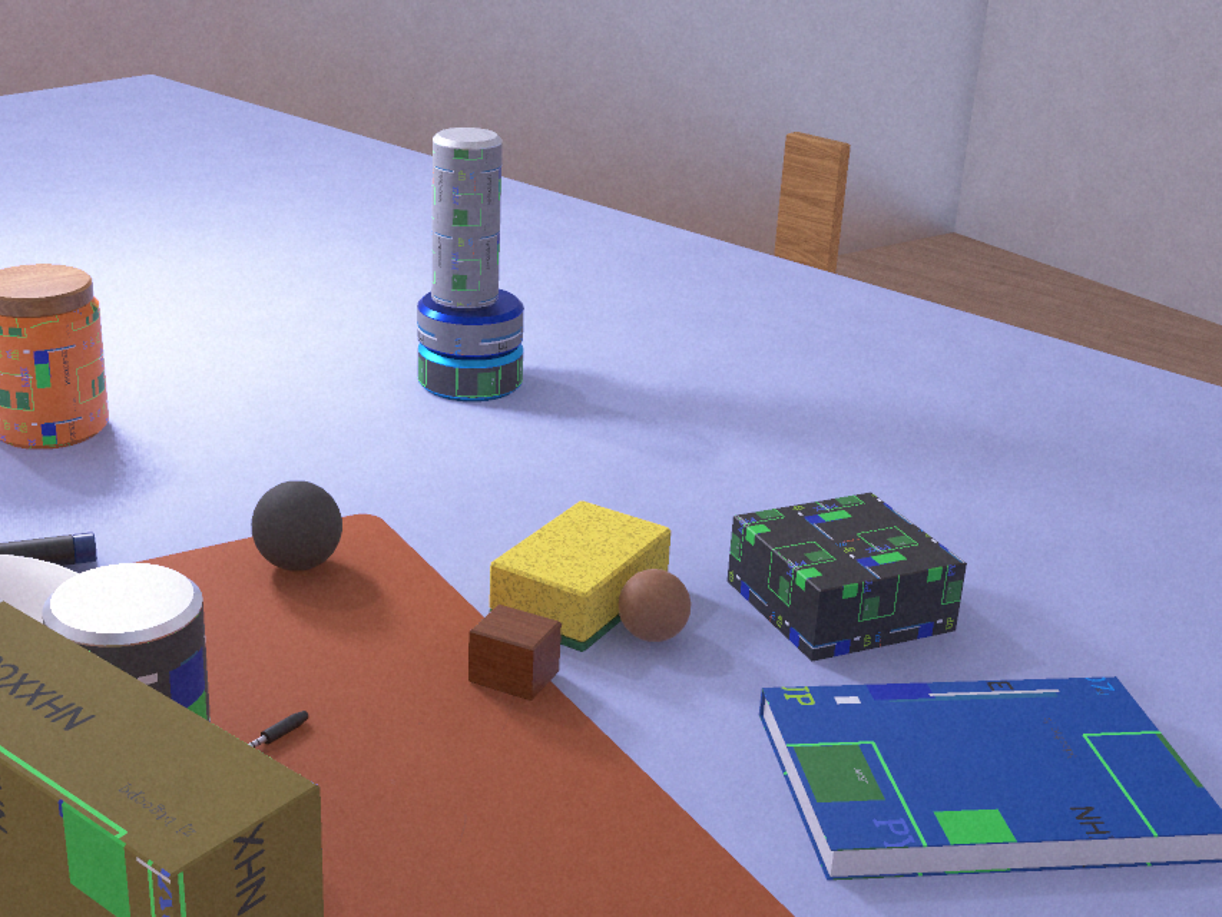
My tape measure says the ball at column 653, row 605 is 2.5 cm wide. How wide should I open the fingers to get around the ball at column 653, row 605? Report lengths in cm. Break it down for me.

Real size: about 2.5 cm (from the question)
There's nothing to calculate: the width is 2.5 cm.
